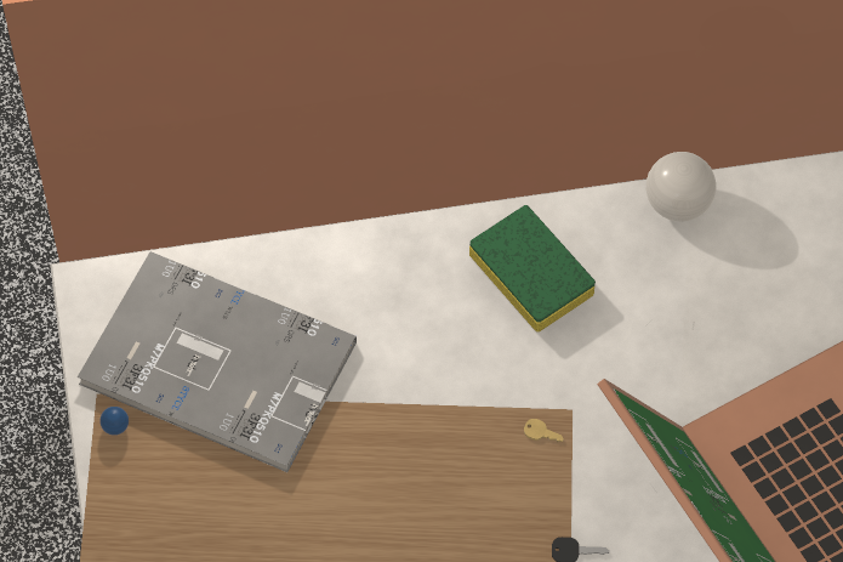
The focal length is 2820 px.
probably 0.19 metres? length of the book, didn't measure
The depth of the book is 2.63 metres.
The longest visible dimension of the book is 0.22 metres.
